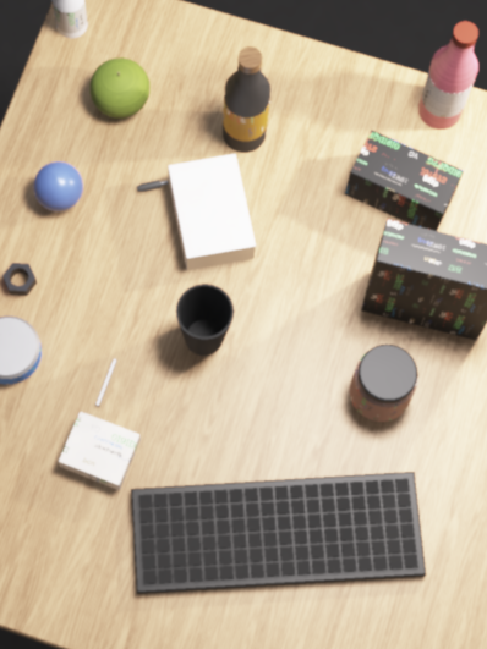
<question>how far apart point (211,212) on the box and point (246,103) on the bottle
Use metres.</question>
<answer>0.16 m</answer>
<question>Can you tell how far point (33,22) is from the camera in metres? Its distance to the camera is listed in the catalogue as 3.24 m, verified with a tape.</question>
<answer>3.24 m</answer>
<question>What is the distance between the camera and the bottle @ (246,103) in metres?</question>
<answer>2.15 m</answer>
